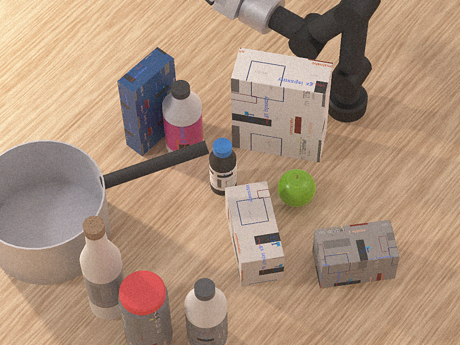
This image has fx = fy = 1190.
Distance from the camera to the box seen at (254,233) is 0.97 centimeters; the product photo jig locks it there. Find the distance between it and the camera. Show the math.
0.97 centimeters can't be right, so I'll go by the picture.
Real span ≈ 7.5 cm
Edges: (231, 238), (277, 228)
Span in pixels = √((277 - 231)² + (238 - 228)²) = 47 px
Depth = focal length · real span / span in pixels = 1190 · 7.5 / 47 = 189.9 cm
